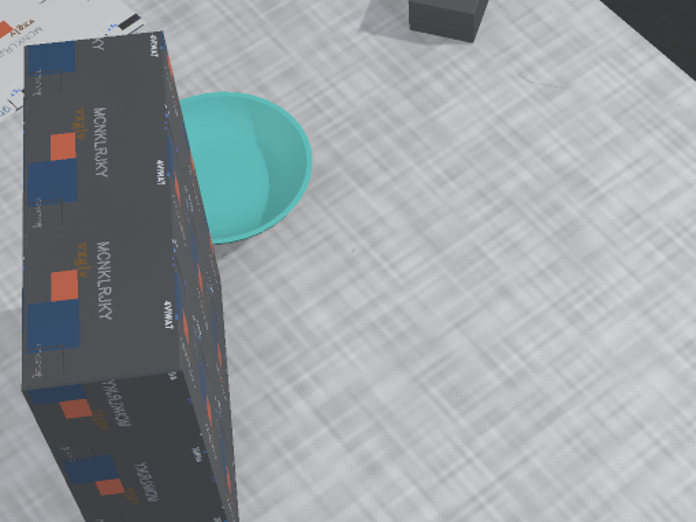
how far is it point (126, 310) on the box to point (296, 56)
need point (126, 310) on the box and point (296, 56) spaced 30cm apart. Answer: About 35.3cm, straight-line.
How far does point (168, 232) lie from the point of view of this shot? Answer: 58.6cm from the camera.
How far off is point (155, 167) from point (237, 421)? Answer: Around 19.2cm, point to point.
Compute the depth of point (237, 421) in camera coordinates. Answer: 75.6cm or so.
